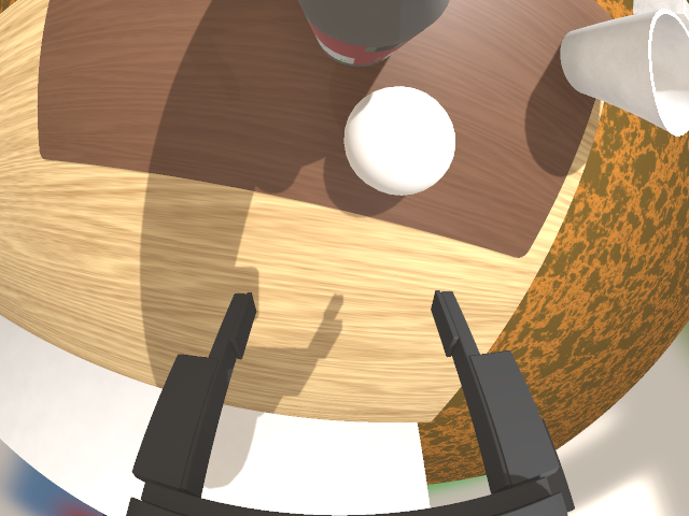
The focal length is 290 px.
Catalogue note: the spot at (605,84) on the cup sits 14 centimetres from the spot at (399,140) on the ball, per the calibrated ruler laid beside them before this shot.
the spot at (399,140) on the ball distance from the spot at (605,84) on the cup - 14 centimetres
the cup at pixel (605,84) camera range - 9 centimetres
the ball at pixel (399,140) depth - 11 centimetres
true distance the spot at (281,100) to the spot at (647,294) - 226 centimetres
